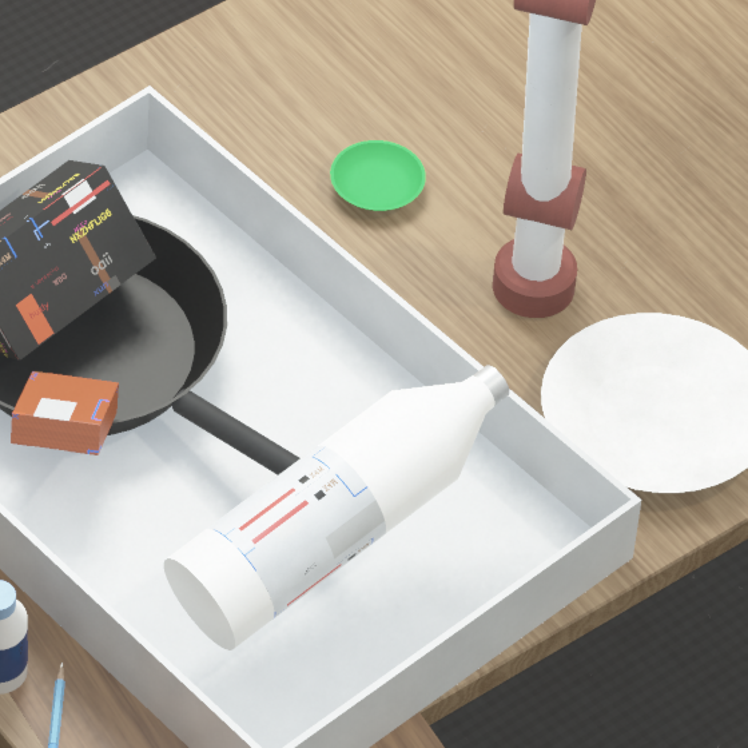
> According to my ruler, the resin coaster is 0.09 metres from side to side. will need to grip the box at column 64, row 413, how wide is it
Roughly 0.08 metres.
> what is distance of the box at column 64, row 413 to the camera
Around 3.8 metres.
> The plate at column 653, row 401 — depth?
Its depth is about 3.92 metres.
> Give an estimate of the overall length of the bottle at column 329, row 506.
My estimate is 0.32 metres.
